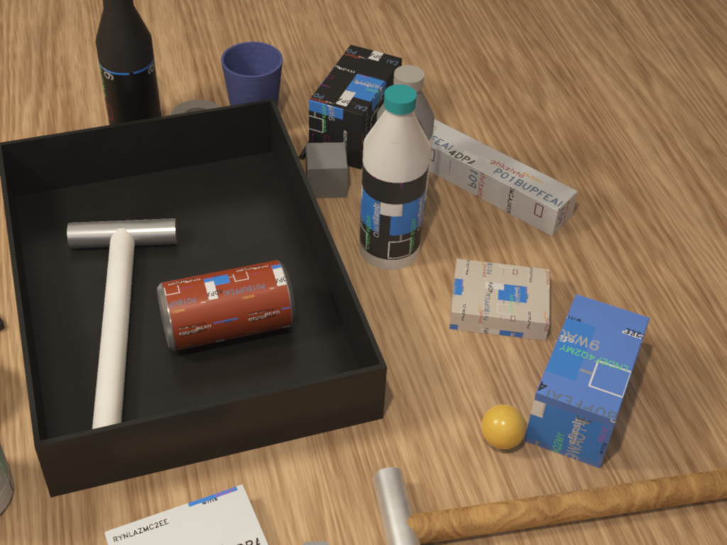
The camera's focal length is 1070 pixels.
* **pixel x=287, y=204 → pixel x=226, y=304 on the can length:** 218 millimeters.
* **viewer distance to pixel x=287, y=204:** 1184 millimeters.
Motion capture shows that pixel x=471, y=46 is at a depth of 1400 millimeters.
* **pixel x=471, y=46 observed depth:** 1400 millimeters.
